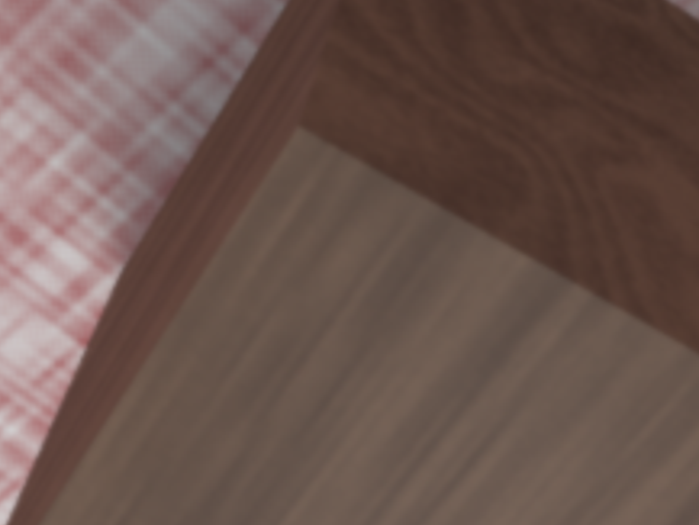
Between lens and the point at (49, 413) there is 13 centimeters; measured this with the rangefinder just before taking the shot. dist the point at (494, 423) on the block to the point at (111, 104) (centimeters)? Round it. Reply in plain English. Straight line: 5 centimeters.
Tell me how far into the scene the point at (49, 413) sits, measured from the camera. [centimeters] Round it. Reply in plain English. 13 centimeters, going by the figure you gave.
